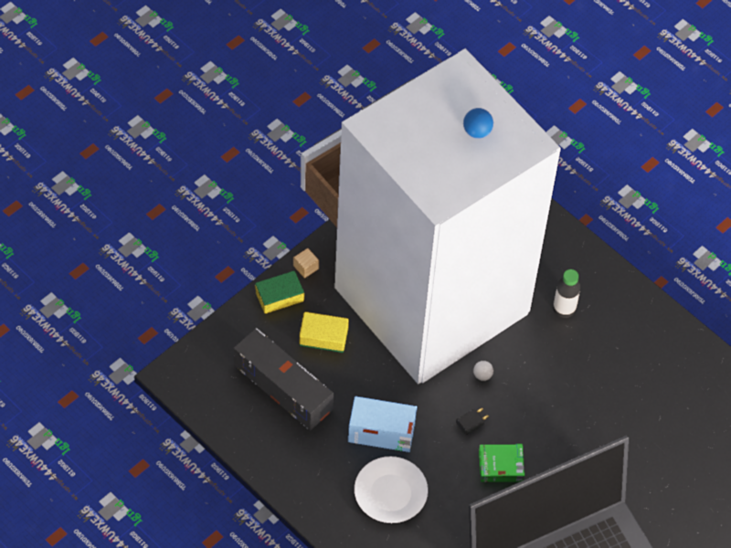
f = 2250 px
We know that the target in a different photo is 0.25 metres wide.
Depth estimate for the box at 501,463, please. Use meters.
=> I'd estimate 4.46 metres.
